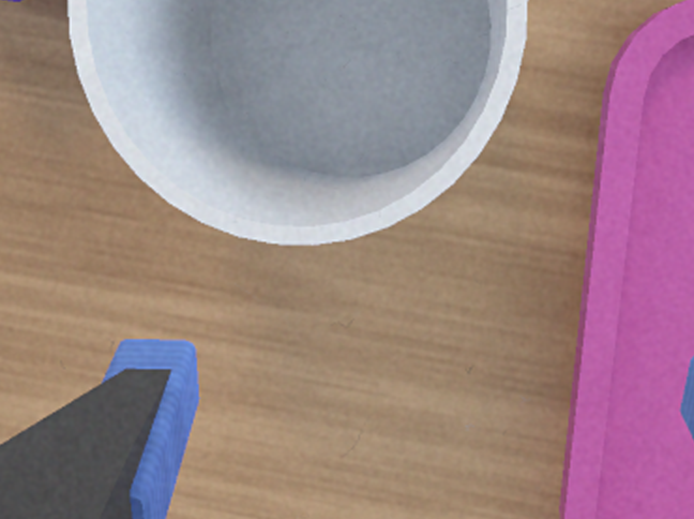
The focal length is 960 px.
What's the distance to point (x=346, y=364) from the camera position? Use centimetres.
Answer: 24.5 centimetres
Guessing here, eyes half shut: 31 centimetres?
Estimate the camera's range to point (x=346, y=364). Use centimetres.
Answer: 24.5 centimetres
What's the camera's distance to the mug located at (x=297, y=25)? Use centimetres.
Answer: 22.7 centimetres
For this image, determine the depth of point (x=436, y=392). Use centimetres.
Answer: 24.4 centimetres
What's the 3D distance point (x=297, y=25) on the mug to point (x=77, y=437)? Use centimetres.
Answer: 15.2 centimetres
